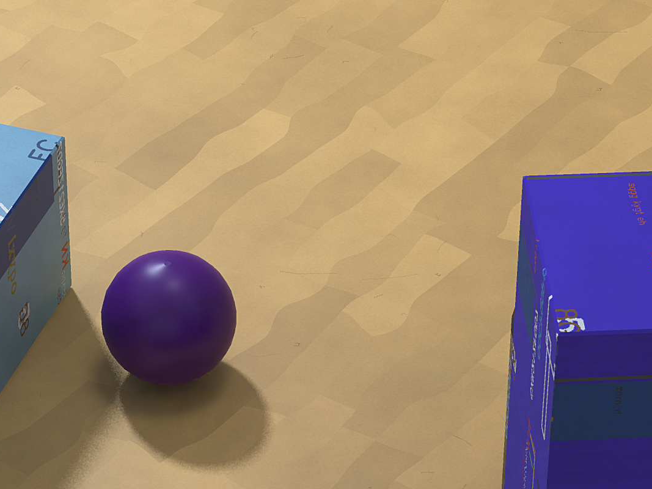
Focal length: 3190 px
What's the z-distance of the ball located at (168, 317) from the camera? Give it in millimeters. 1123
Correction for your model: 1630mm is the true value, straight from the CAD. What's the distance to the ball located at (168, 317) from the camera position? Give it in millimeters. 1630
